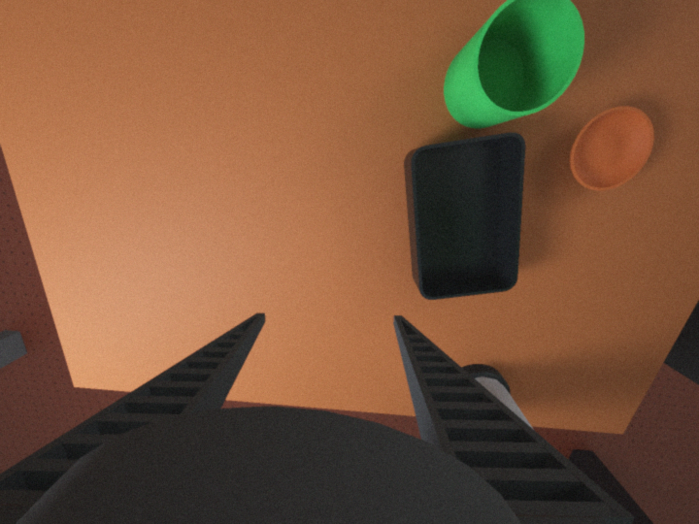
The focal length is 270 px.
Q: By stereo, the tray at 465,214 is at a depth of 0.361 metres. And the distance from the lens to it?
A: 0.361 metres
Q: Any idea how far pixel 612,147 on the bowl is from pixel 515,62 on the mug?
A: ~0.158 metres
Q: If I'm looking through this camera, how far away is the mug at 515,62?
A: ~0.304 metres
